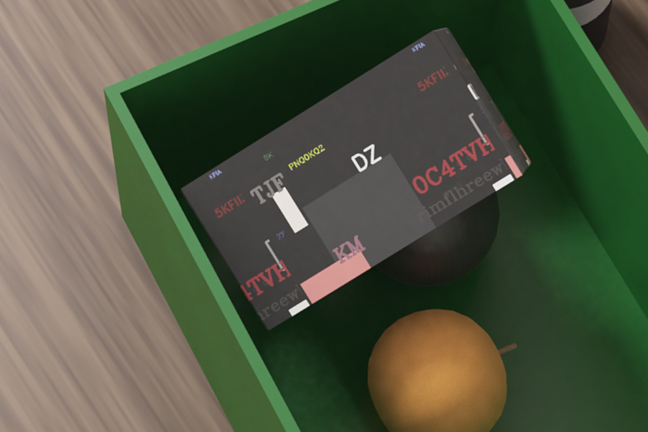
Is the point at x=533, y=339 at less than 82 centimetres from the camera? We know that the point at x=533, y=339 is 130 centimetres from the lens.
no
